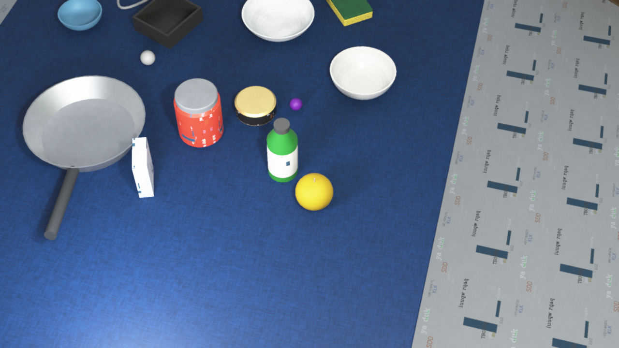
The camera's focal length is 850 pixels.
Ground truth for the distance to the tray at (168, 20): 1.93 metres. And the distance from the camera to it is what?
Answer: 1.93 metres.
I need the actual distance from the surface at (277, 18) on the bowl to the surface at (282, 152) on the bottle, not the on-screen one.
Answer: 0.47 metres.
